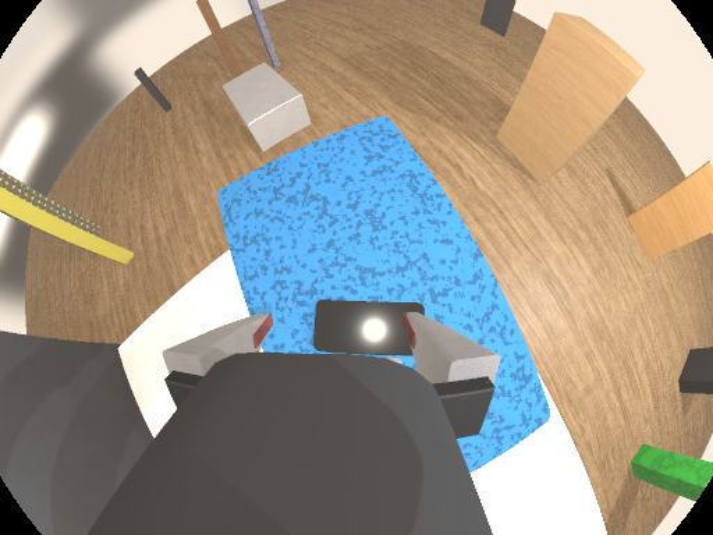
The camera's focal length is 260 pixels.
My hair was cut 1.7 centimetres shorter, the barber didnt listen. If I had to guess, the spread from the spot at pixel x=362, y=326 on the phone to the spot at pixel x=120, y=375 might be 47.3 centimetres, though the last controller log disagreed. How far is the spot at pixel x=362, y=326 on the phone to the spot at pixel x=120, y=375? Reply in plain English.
The direct distance between the spot at pixel x=362, y=326 on the phone and the spot at pixel x=120, y=375 works out to 53.7 centimetres.
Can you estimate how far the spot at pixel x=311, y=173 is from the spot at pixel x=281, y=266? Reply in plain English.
A straight line from the spot at pixel x=281, y=266 to the spot at pixel x=311, y=173 would be 17.6 centimetres long.
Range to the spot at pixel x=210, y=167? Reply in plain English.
The distance between the lens and the spot at pixel x=210, y=167 is 144.4 centimetres.
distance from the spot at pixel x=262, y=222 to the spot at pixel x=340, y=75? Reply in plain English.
The direct distance between the spot at pixel x=262, y=222 and the spot at pixel x=340, y=75 works out to 179.8 centimetres.
